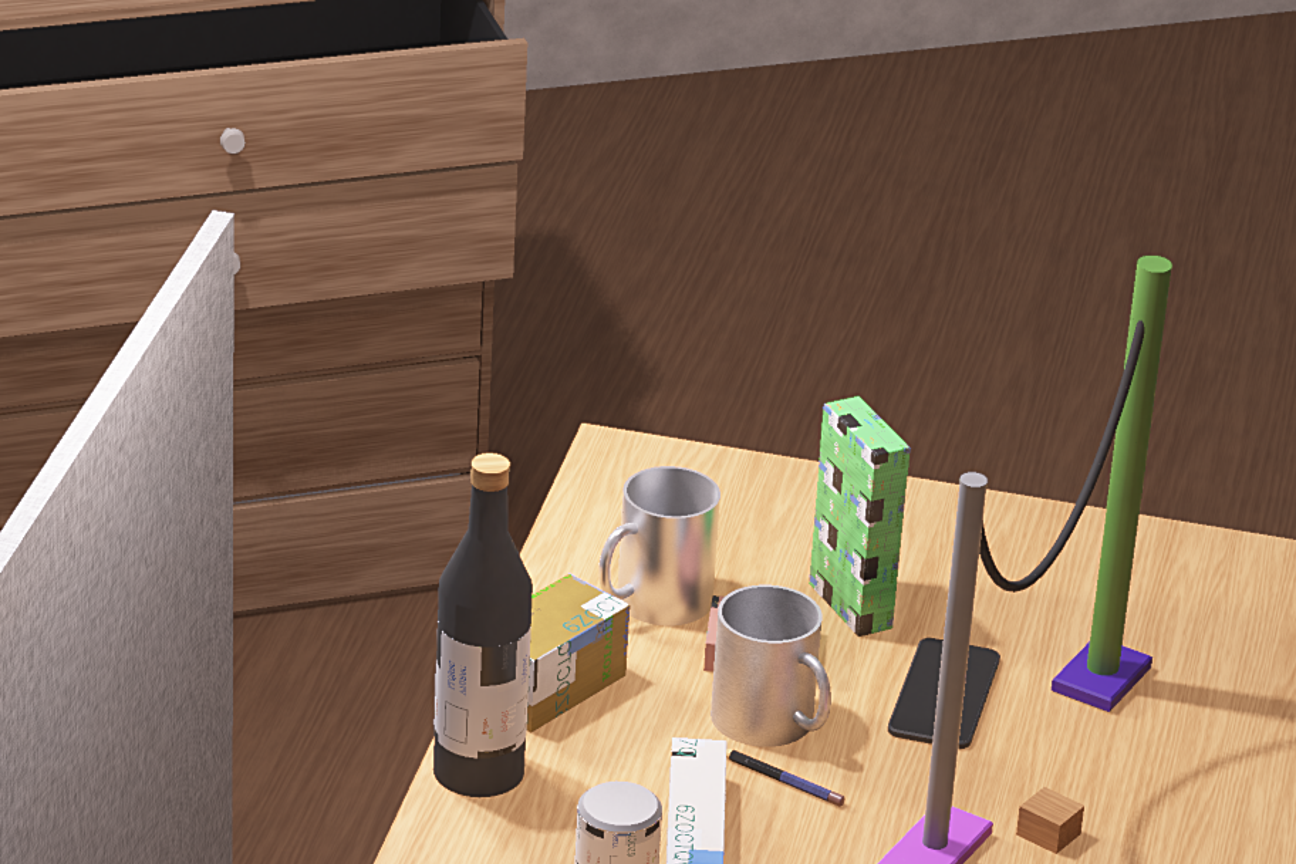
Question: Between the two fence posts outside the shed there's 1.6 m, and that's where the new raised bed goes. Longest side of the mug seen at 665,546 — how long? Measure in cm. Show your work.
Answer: Distance from the camera ≈ 395.7 cm
Endpoints: (653, 623), (664, 467)
Span in the image = √((664 − 653)² + (623 − 467)²) = 156 px
Focal length ≈ 4520 px
True span = distance from the camera × span in the image / focal length = 395.7 × 156 / 4520 = 13.7 cm
